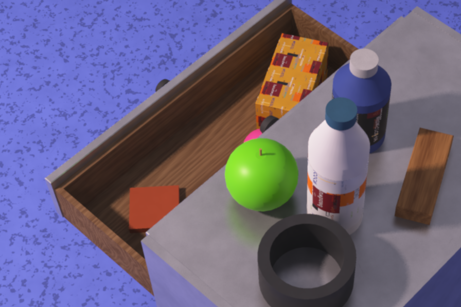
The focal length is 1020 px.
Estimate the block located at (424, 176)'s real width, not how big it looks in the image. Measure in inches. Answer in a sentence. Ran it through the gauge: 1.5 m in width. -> I think there's been a mix-up: it looks like 1.5 in, not 1.5 m.
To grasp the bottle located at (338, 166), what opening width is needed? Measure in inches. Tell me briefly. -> Looks like 2.3 in.
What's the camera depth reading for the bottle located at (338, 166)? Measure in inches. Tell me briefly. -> 39.1 in or so.
